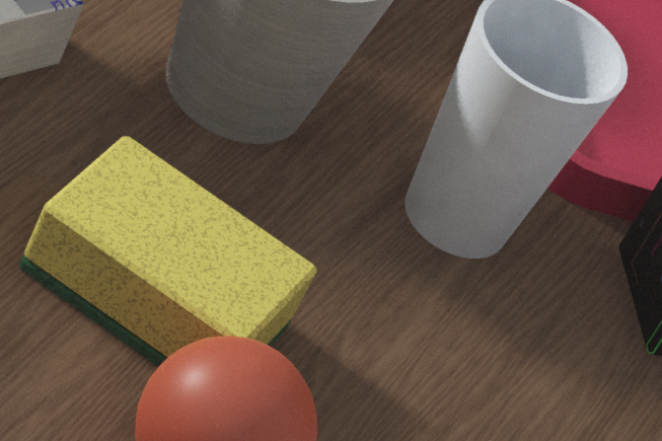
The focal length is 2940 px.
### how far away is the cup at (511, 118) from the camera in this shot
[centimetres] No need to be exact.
119 cm

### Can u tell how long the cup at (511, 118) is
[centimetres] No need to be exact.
12 cm

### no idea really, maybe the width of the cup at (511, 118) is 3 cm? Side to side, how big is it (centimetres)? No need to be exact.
6 cm

